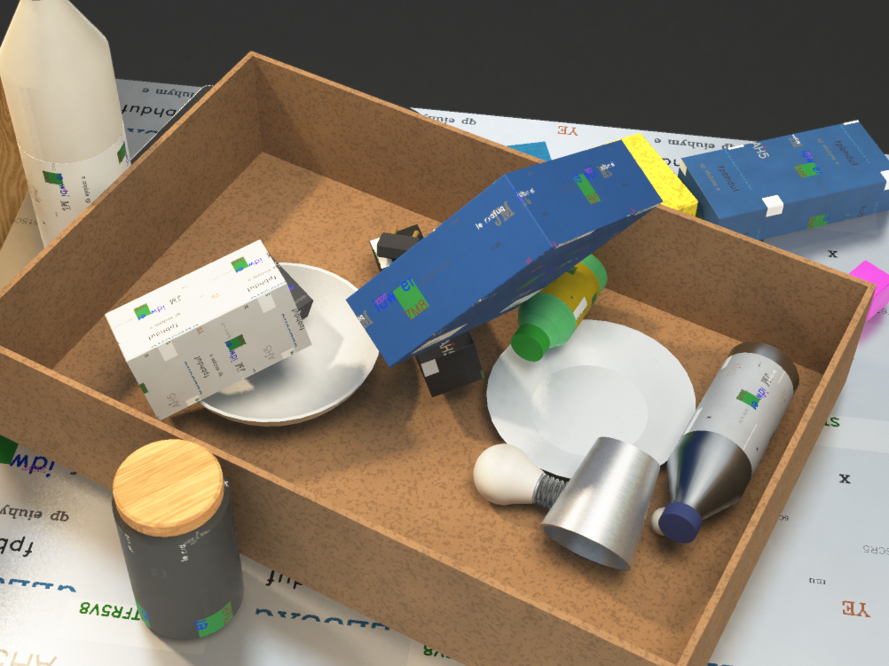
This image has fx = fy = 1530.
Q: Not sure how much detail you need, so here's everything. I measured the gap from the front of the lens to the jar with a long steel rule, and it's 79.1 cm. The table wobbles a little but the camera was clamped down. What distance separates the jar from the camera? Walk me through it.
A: Distance = 79.1 cm (given)
There's nothing to calculate: the depth is 79.1 cm.
